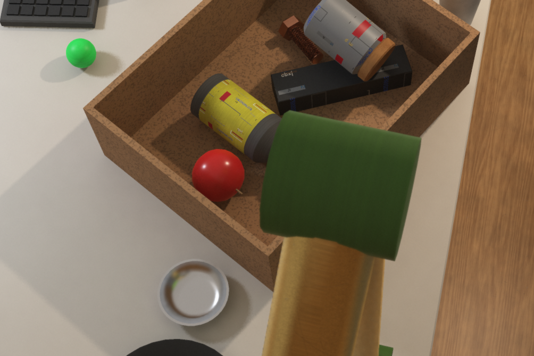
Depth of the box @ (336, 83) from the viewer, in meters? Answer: 1.31
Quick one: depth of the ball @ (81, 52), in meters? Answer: 1.32
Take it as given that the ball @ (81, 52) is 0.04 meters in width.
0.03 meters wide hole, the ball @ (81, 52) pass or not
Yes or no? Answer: No
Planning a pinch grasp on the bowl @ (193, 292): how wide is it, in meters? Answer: 0.09
